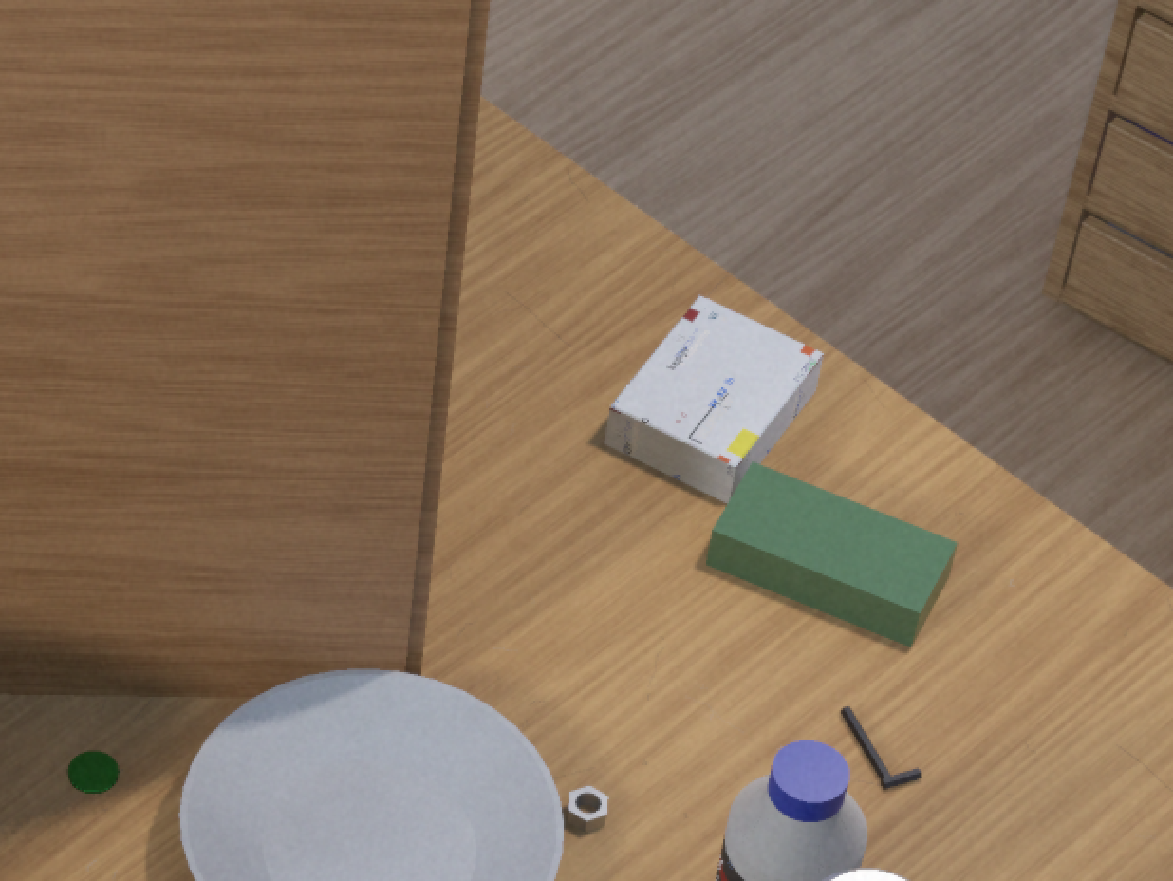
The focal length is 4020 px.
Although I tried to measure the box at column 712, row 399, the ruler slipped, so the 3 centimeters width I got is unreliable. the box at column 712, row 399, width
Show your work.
Distance from the camera ≈ 180.7 cm
Endpoints: (655, 353), (773, 443)
Apparent size = sqrt((773 - 655)^2 + (443 - 353)^2) = 148 px
Real size = distance from the camera * apparent size / focal length = 180.7 * 148 / 4020 = 6.7 cm
